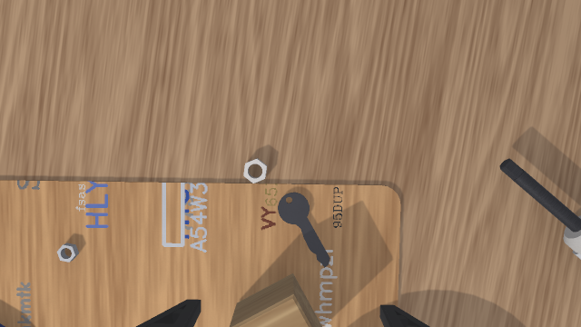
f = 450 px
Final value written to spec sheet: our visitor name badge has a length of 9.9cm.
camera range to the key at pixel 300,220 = 26.8cm
